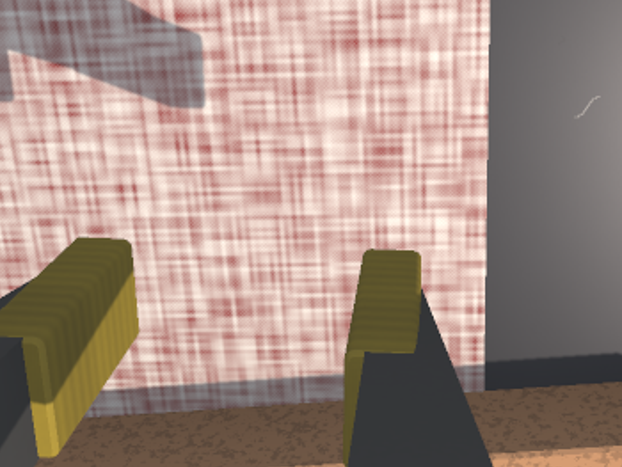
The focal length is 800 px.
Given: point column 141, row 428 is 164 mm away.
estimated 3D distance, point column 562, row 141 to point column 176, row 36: 70 mm
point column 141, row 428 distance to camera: 164 mm
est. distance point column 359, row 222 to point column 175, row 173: 35 mm
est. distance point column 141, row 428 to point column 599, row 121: 105 mm
